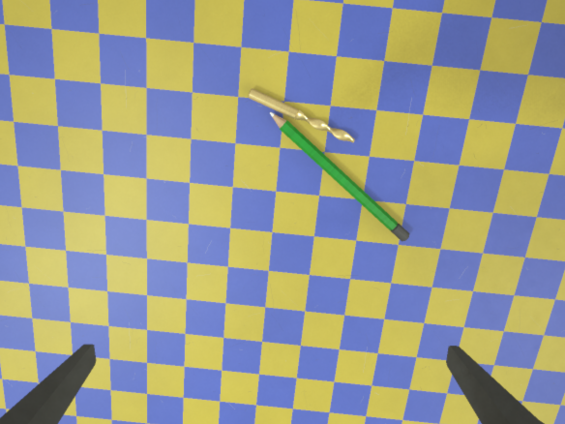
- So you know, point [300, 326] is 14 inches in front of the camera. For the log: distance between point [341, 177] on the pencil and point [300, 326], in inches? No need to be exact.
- 6 inches
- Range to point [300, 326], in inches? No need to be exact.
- 14 inches
